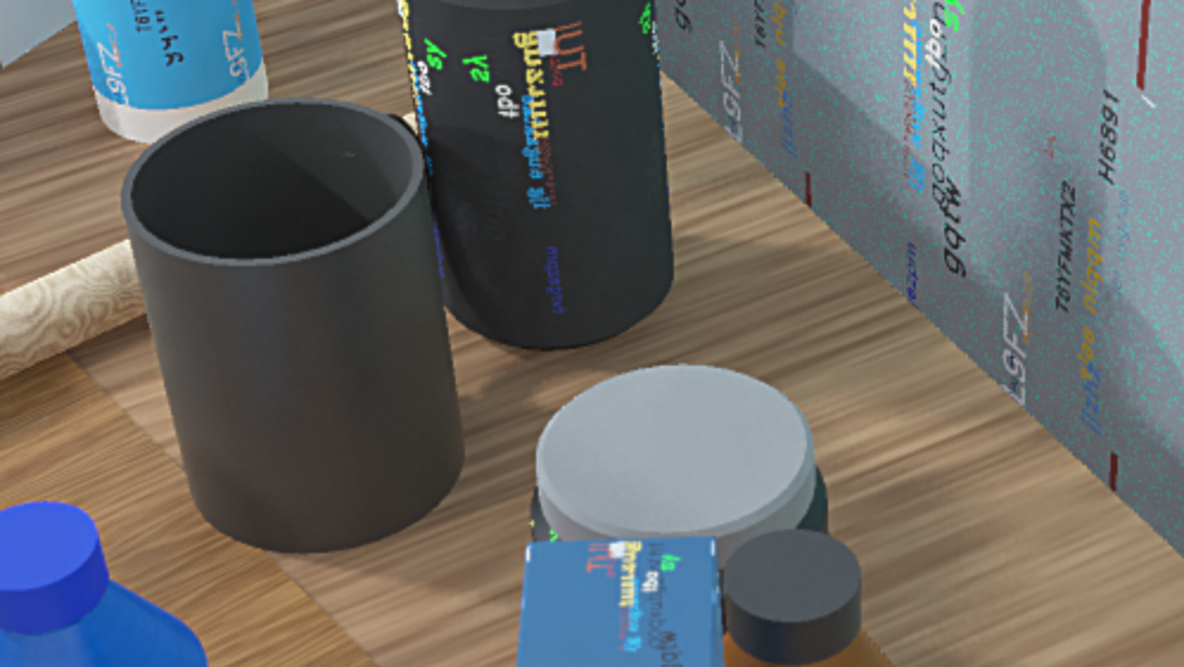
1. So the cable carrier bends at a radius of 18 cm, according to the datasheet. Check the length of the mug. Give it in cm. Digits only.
14
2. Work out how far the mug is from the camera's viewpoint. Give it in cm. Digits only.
75
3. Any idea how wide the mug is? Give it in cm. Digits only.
8
